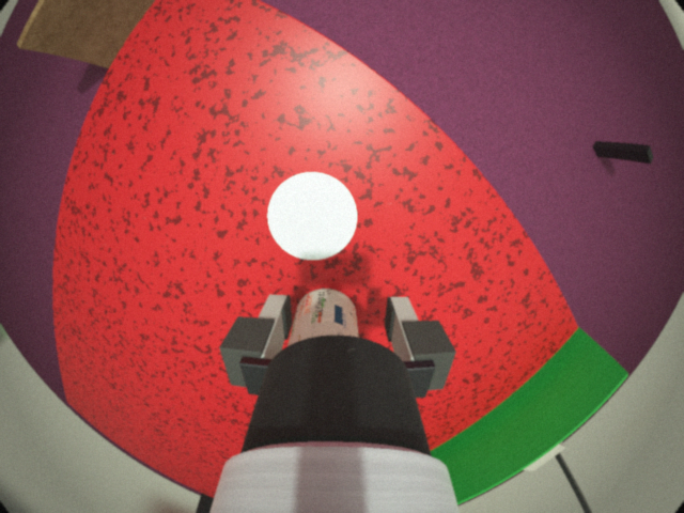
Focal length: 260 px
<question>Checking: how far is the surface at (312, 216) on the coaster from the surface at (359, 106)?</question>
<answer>4.6in</answer>
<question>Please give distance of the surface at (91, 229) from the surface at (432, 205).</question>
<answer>17.5in</answer>
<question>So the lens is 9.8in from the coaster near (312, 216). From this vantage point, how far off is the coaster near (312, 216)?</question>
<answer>9.8in</answer>
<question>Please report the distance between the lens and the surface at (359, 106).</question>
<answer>8.5in</answer>
